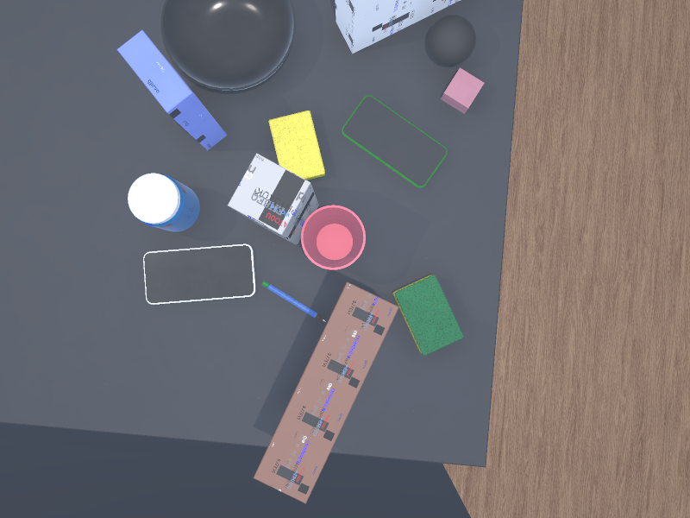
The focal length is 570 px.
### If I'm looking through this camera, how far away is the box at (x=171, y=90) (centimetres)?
64 cm.

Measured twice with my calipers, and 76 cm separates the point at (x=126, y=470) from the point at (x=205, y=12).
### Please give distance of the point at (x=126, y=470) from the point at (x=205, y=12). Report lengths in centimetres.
76 cm.

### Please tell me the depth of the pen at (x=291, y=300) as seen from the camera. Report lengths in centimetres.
82 cm.

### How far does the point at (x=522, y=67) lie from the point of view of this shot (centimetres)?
154 cm.

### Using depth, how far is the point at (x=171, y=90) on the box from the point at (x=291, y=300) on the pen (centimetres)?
33 cm.

